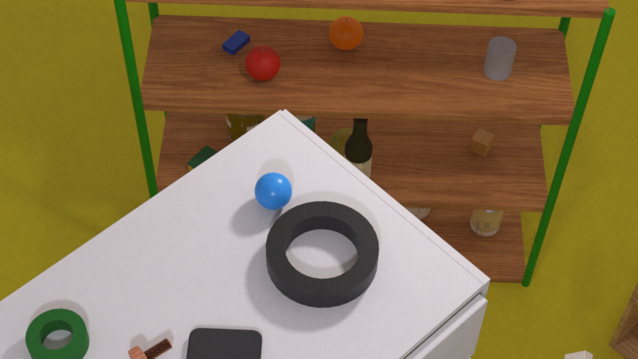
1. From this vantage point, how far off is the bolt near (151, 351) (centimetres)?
~102.5cm
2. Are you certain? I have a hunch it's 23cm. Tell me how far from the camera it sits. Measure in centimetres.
~102.5cm
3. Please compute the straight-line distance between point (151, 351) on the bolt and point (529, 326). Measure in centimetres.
~171.3cm
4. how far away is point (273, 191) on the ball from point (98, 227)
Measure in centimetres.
~171cm
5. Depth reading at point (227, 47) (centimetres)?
~226.8cm
